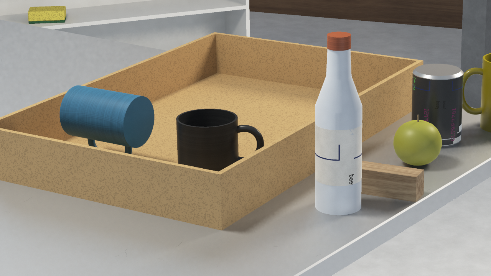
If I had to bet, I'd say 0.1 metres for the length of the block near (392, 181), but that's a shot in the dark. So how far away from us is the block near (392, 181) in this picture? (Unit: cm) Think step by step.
True size: about 8.2 cm
Edge pixels: (361, 177), (423, 186)
Size in pixels = sqrt((423 - 361)^2 + (186 - 177)^2) = 63 px
Focal length: about 1300 px
Distance = focal length * true size / size in pixels = 1300 * 8.2 / 63 = 169.2 cm
